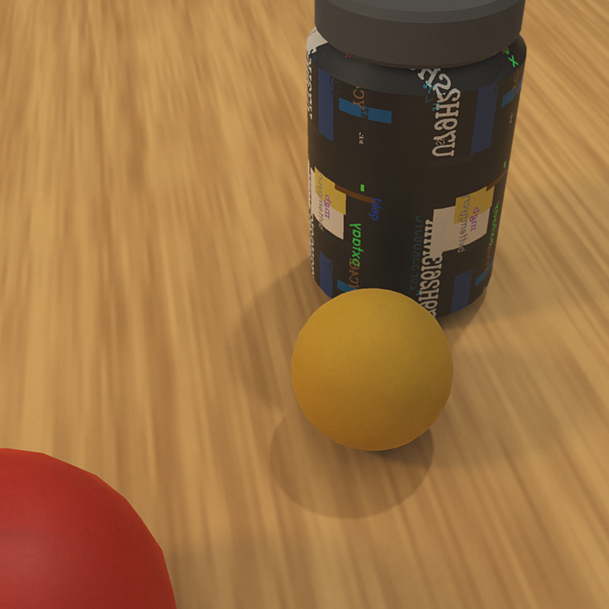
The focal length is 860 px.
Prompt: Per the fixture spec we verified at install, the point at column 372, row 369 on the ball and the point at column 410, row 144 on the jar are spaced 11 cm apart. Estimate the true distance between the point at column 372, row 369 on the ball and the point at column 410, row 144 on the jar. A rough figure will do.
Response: 11 cm.

